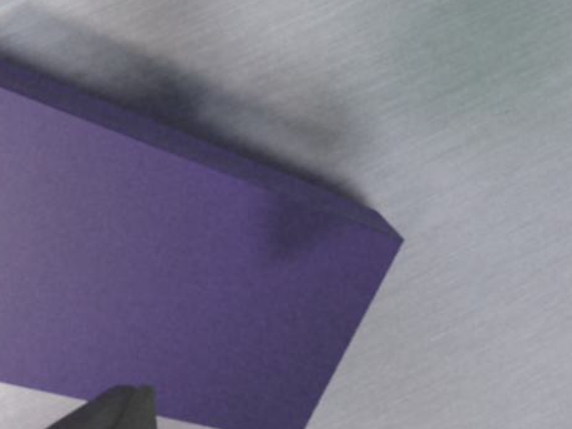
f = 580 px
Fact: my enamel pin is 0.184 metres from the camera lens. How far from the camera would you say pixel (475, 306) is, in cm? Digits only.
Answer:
18.7
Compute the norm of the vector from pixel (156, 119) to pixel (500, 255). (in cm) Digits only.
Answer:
11.2
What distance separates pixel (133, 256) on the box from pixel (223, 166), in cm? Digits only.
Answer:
2.9
